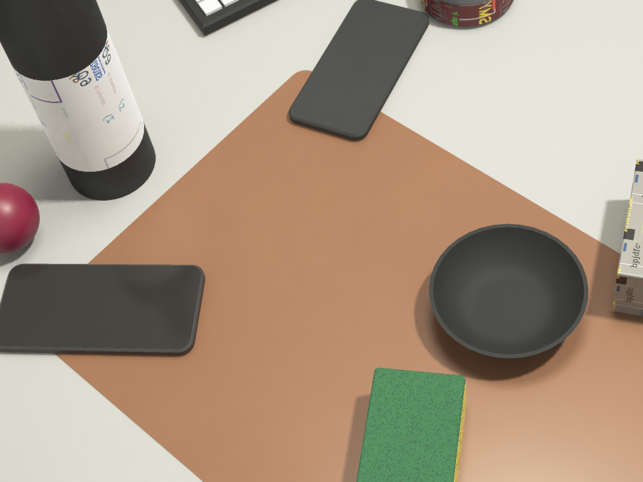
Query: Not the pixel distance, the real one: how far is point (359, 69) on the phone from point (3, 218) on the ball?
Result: approx 32.3cm
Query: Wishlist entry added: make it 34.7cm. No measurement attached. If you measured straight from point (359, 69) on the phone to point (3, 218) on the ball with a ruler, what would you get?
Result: About 32.3cm, straight-line.
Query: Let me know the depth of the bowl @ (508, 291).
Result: About 88.4cm from the camera.
